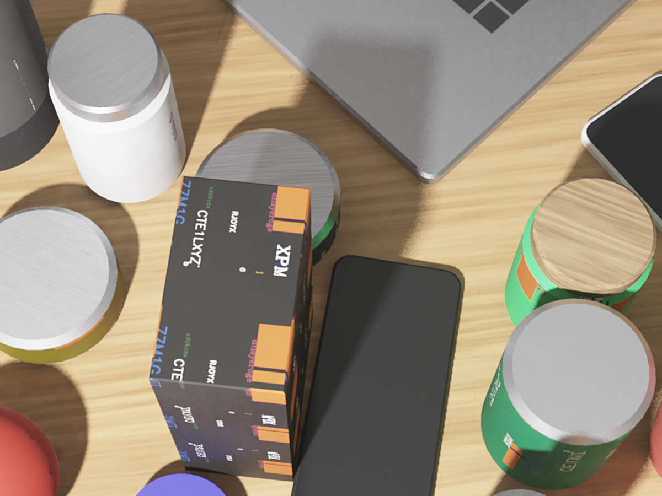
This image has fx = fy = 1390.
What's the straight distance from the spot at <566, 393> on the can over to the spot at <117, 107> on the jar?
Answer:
Estimated: 26.8 cm.
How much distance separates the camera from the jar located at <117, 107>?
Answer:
That's 71.4 cm.
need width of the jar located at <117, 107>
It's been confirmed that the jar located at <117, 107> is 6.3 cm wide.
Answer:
You said it's 6.3 cm.
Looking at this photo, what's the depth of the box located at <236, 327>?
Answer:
The depth is 61 cm.
